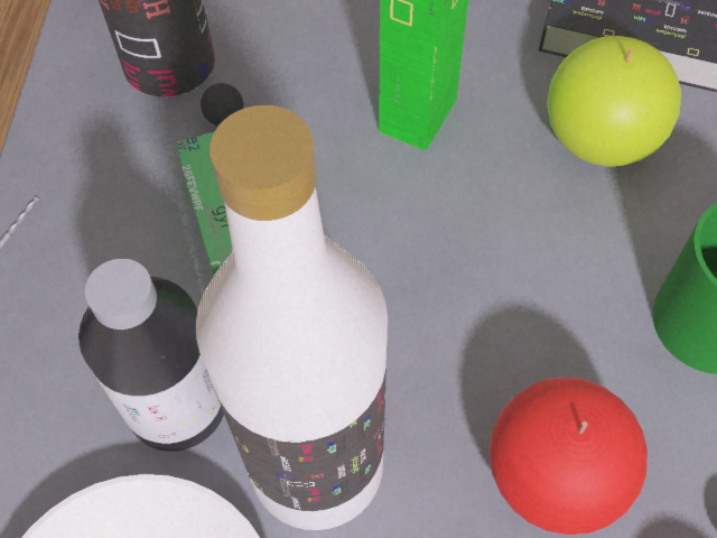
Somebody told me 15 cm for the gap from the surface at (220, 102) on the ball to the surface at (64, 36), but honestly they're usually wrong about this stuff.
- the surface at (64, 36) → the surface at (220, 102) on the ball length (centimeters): 15.3
